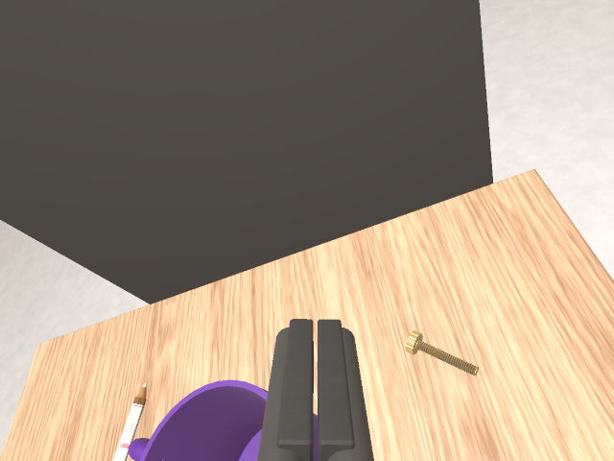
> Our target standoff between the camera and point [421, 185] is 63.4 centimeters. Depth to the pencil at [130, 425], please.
Approx. 29.9 centimeters
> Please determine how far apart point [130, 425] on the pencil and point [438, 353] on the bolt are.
Approx. 23.8 centimeters
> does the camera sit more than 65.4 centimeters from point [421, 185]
No
